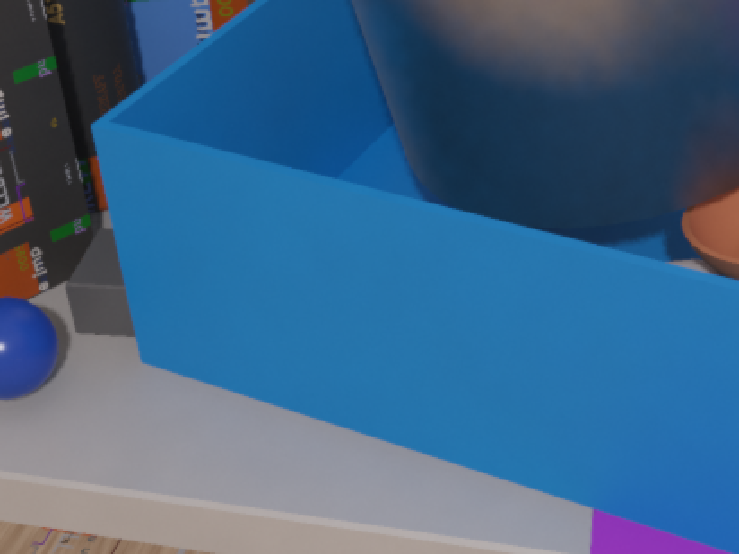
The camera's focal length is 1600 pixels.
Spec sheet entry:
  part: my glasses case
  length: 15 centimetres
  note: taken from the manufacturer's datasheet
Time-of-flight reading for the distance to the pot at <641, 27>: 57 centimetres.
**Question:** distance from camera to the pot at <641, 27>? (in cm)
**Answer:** 57 centimetres

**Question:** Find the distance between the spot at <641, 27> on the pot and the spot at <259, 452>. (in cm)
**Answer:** 23 centimetres

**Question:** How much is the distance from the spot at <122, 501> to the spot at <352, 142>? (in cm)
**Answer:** 25 centimetres

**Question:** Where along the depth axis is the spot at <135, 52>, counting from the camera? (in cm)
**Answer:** 83 centimetres

